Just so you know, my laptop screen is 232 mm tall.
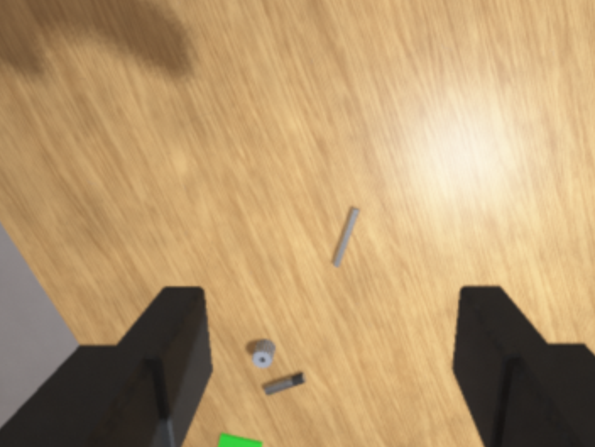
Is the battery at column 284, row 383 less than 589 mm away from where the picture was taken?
Yes.
